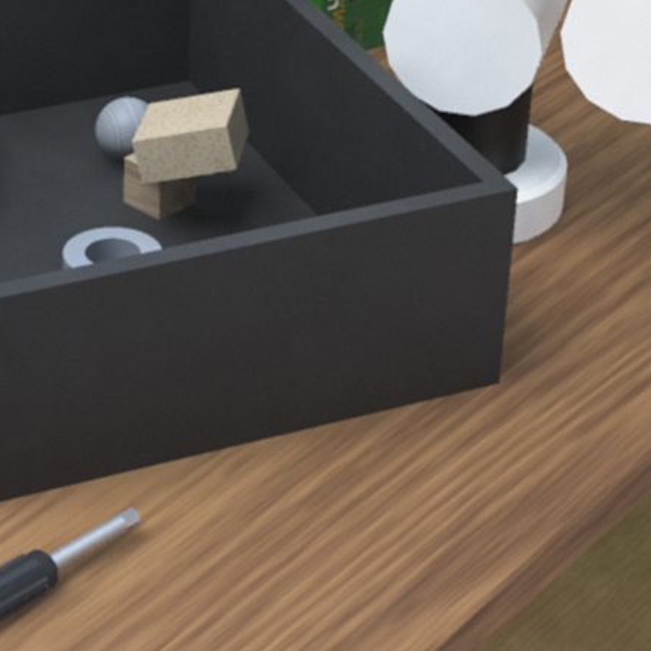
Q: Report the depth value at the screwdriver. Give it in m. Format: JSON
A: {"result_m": 1.21}
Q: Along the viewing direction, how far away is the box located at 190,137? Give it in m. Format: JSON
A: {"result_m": 1.47}
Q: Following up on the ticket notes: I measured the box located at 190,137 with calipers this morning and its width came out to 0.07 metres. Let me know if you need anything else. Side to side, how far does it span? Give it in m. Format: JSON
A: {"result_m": 0.07}
